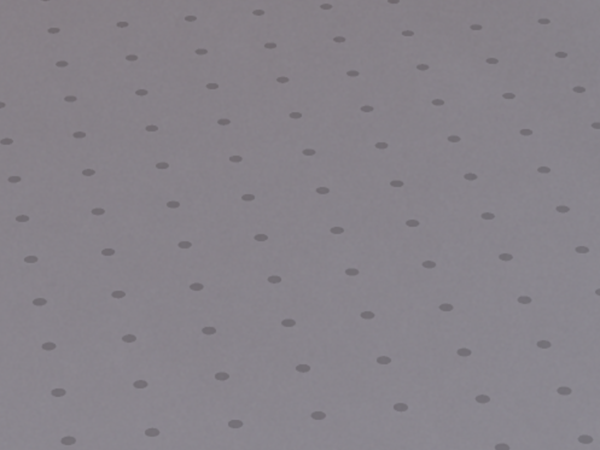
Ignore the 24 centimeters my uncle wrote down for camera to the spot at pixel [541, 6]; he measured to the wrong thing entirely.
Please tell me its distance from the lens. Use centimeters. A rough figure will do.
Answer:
92 centimeters.
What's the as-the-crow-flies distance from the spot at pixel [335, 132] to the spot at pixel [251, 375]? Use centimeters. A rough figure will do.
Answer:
12 centimeters.
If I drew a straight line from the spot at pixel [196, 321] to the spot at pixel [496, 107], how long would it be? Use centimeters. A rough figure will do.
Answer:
13 centimeters.
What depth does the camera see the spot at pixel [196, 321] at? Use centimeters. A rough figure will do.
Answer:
78 centimeters.
